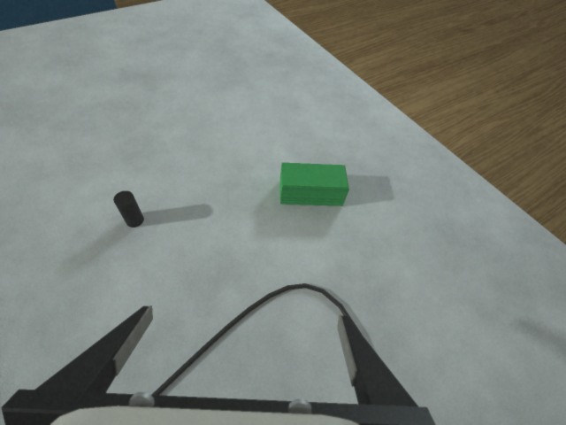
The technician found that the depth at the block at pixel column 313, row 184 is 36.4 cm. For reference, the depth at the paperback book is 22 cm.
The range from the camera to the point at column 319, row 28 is 241.5 cm.
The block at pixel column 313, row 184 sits 36.4 cm from the camera.
